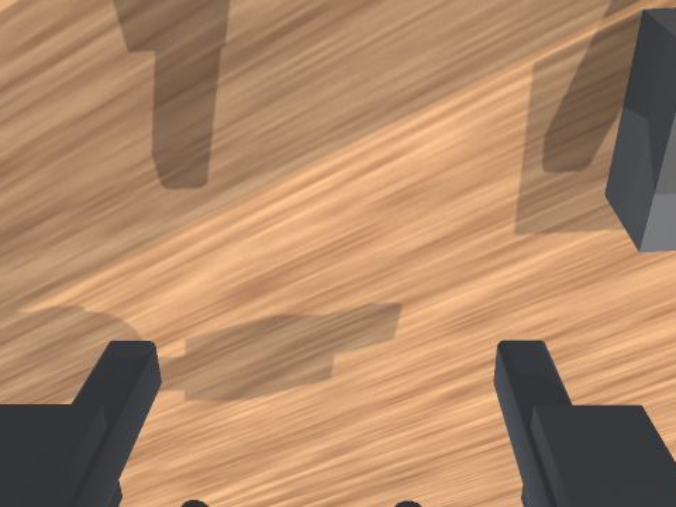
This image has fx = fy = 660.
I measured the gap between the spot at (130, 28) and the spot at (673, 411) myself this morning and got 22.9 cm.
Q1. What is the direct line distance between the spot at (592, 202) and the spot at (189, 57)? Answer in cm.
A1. 11.9 cm

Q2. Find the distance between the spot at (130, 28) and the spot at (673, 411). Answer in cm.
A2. 22.9 cm

